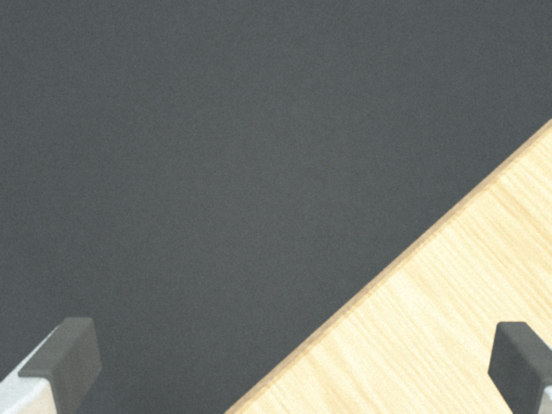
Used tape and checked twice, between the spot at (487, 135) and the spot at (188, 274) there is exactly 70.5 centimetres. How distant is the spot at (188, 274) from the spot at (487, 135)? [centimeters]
70.5 centimetres, going by the figure you gave.
